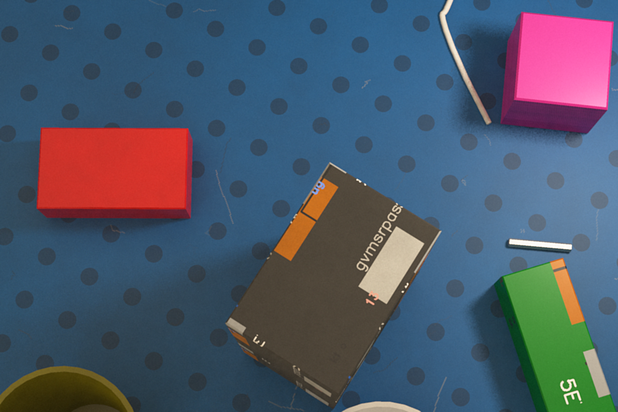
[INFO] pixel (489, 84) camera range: 0.797 m
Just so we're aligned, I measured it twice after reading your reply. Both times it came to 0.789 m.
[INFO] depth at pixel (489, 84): 0.789 m
